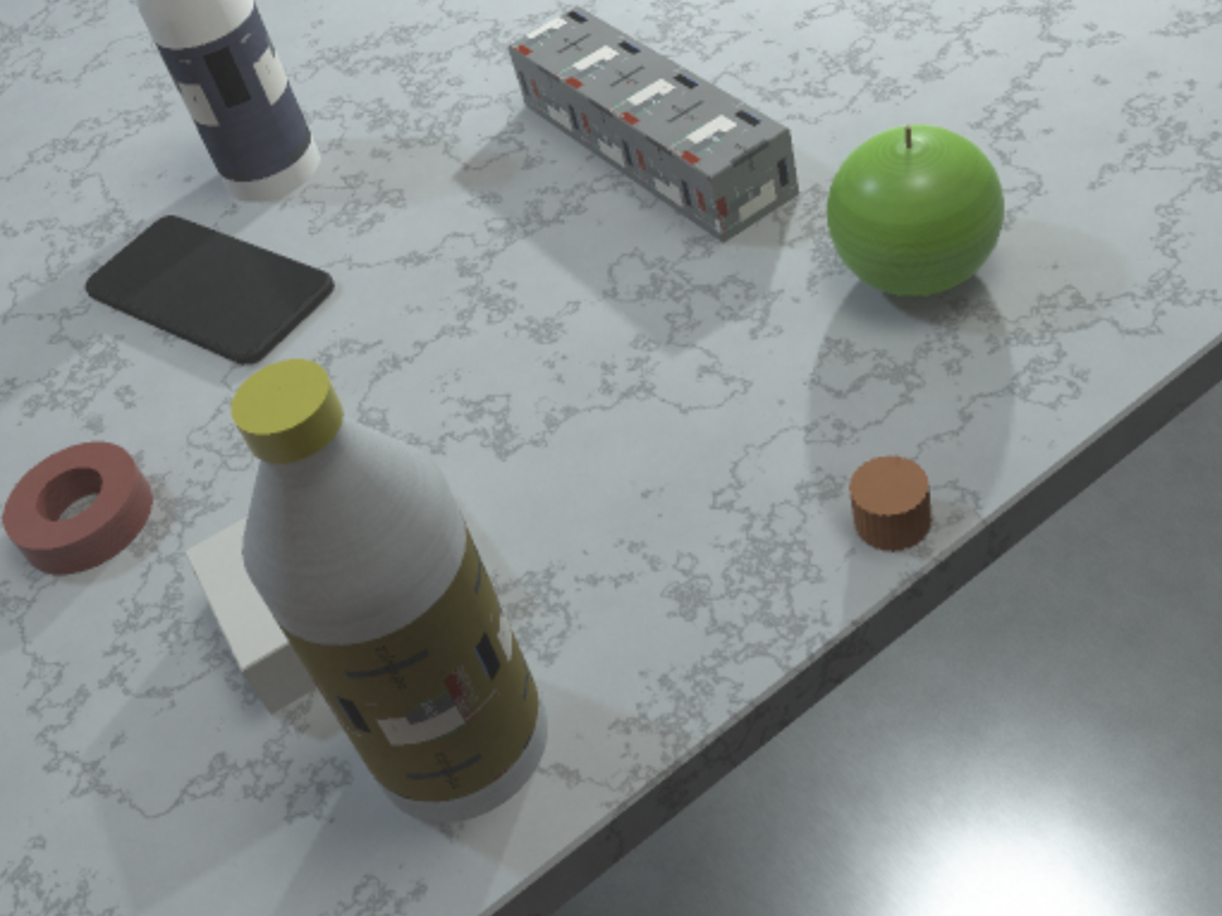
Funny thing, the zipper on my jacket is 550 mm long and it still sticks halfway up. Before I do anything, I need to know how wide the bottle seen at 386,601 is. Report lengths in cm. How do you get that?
Depth ≈ 46.7 cm
Endpoints: (286, 634), (472, 541)
Size in the image = sqrt((472 - 286)^2 + (634 - 541)^2) = 208 px
Focal length ≈ 1470 px
Physical size = depth * size in the image / focal length = 46.7 * 208 / 1470 = 6.6 cm
